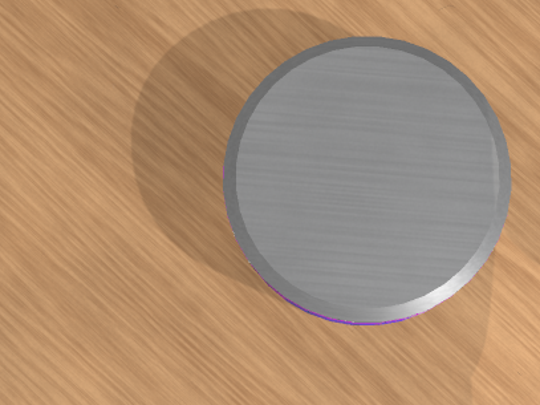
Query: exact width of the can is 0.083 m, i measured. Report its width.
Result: The span of the can from edge to edge is 0.083 m.
